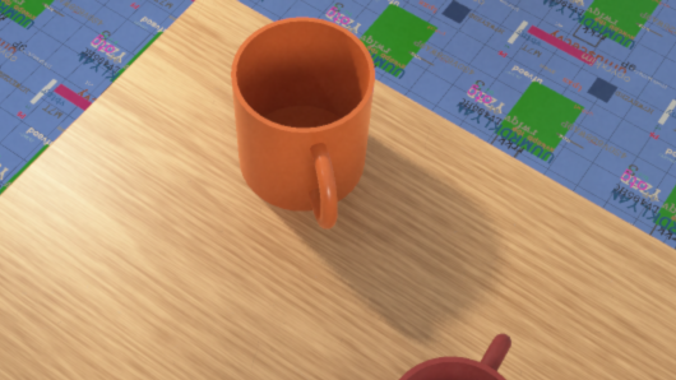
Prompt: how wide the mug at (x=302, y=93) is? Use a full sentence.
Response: The physical width of the mug at (x=302, y=93) comes out to 3.2 inches.

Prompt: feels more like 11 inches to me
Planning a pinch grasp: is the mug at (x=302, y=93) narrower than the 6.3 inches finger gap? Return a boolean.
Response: true

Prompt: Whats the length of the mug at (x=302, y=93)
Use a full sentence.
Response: The span of the mug at (x=302, y=93) along its longest direction is 4.7 inches.

